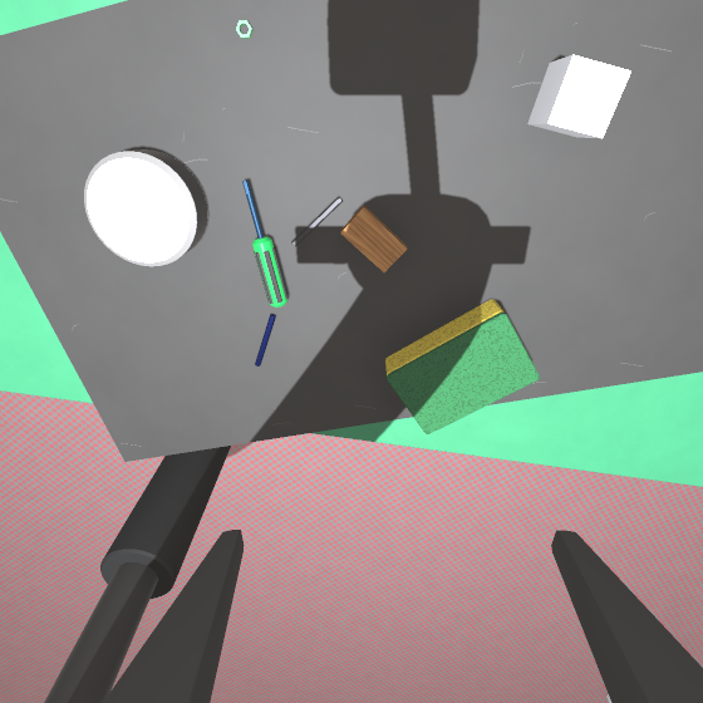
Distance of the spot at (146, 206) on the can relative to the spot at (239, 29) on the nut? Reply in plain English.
Measured point to point, the spot at (239, 29) on the nut and the spot at (146, 206) on the can are 14 cm apart.
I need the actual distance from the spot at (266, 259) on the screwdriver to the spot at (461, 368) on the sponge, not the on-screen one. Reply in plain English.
Between the spot at (266, 259) on the screwdriver and the spot at (461, 368) on the sponge, the distance is 18.9 cm.
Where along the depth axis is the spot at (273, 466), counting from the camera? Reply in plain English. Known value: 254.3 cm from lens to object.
Measured from the camera, the spot at (273, 466) is 254.3 cm away.
